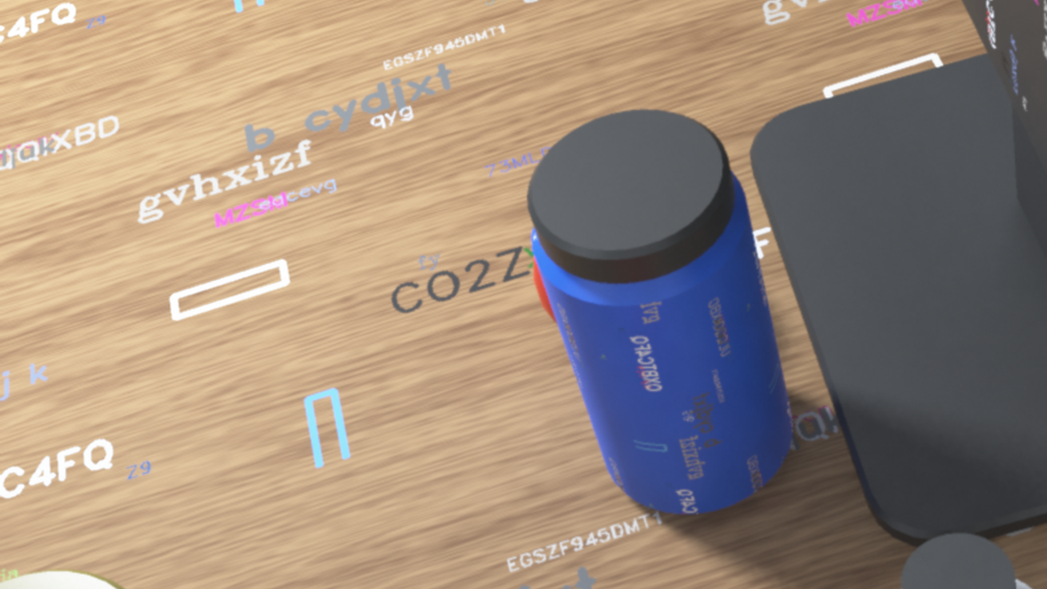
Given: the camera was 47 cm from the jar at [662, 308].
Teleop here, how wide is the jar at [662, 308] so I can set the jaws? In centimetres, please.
About 5.3 cm.
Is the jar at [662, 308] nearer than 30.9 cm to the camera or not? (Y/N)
N.
